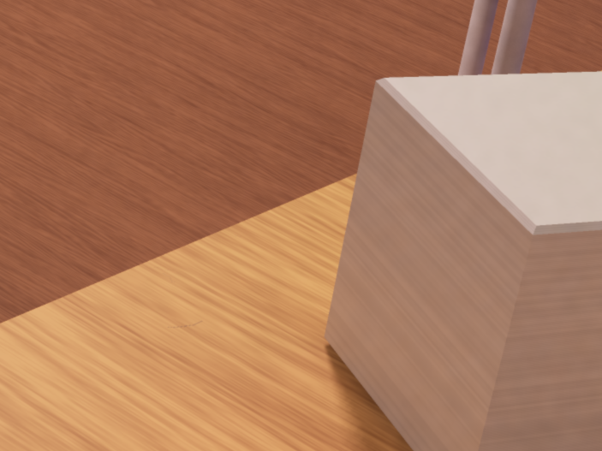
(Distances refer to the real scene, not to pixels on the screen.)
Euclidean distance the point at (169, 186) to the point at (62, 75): 28 centimeters
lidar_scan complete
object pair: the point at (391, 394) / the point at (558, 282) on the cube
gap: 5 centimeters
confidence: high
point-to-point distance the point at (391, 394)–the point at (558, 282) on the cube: 5 centimeters
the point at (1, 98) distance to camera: 239 centimeters
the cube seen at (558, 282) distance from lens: 31 centimeters
